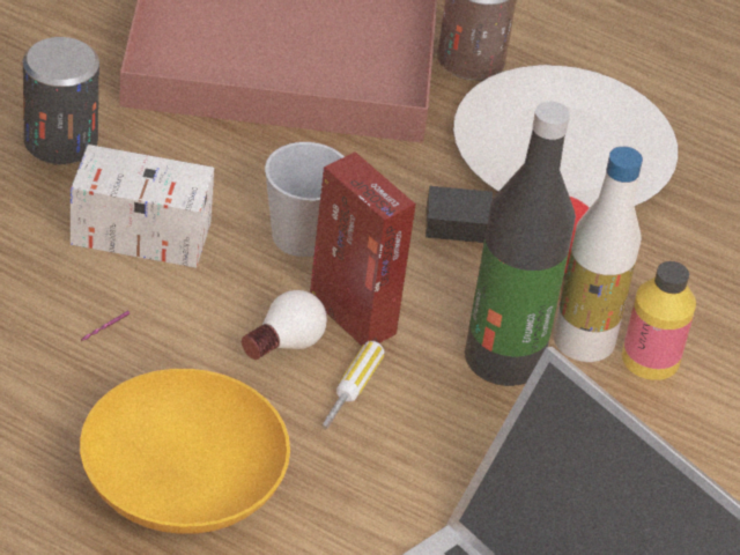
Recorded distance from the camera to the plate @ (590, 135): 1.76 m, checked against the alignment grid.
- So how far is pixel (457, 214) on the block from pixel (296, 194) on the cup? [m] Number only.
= 0.12
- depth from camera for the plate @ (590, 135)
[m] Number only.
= 1.76
